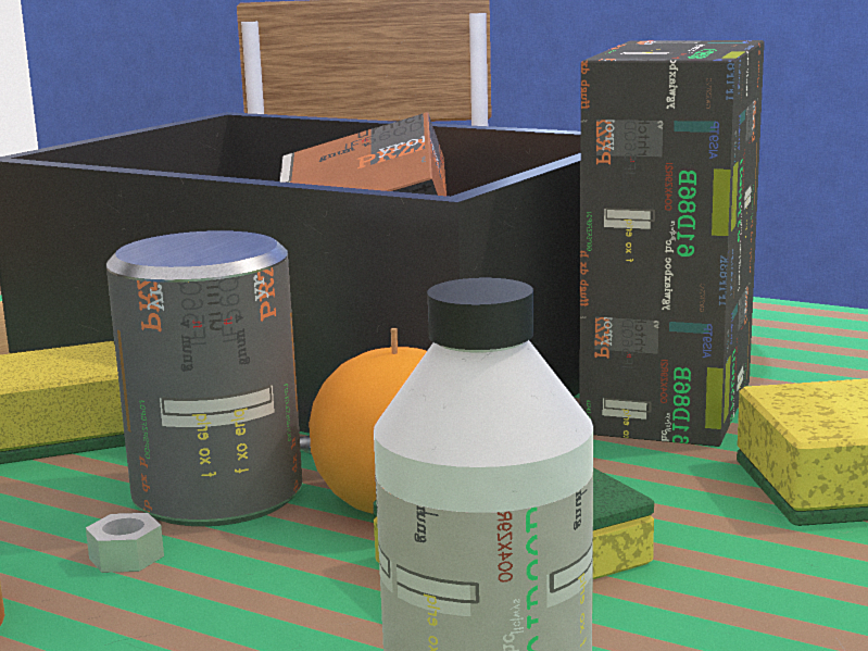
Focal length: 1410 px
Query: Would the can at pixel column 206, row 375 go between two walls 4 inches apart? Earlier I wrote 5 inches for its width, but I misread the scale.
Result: Yes
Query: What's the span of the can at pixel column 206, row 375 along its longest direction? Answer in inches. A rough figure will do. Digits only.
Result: 5
